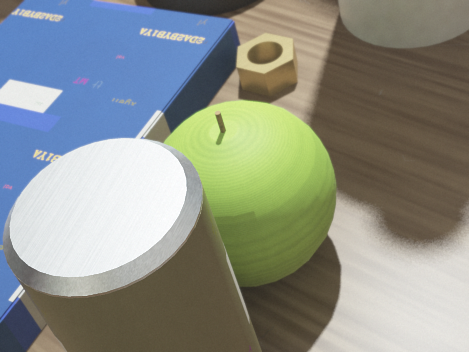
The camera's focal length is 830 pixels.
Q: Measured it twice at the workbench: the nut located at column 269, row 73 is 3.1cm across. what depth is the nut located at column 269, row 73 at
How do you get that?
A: Real size ≈ 3.1 cm, as given
Edges: (237, 70), (296, 58)
Size in the image = √((296 - 237)² + (70 - 58)²) = 60 px
Distance = focal length · real size / size in the image = 830 · 3.1 / 60 = 42.9 cm
